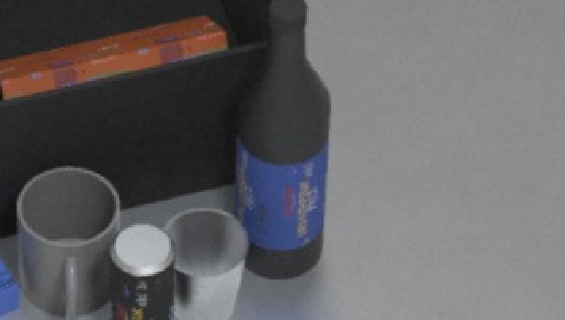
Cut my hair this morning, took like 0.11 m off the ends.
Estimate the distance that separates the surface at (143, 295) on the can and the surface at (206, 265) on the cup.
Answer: 0.14 m
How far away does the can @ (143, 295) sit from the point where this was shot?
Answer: Looks like 3.49 m.
